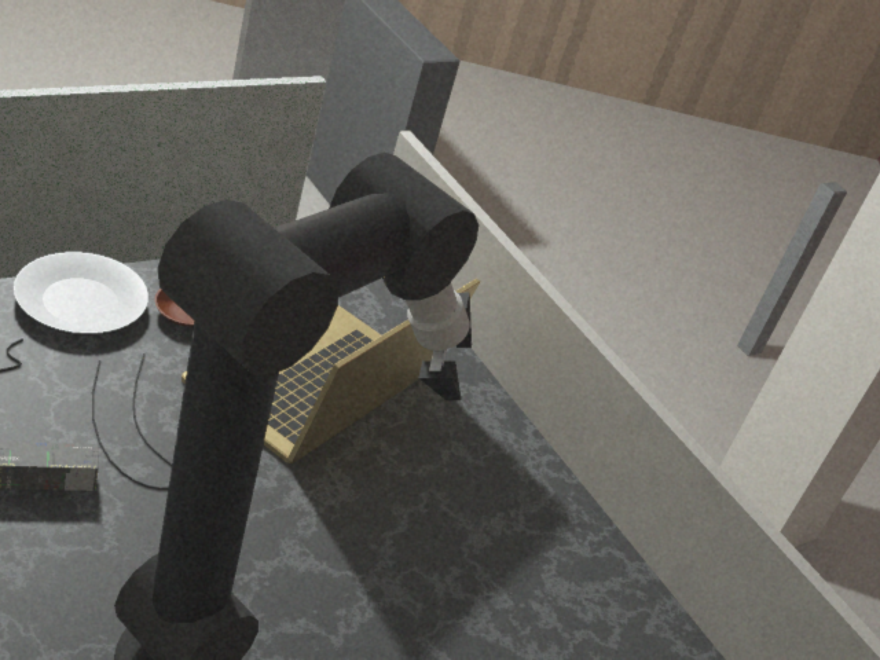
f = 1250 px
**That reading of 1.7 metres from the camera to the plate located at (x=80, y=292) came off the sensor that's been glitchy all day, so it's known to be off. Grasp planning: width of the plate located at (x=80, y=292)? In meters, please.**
0.18 metres

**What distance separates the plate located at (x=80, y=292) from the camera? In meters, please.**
1.83 metres

